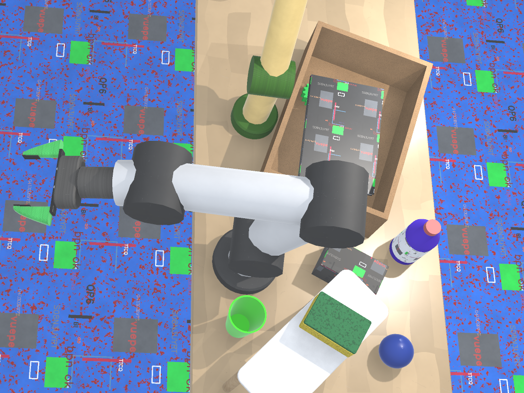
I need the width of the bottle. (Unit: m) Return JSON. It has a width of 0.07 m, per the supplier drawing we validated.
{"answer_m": 0.07}

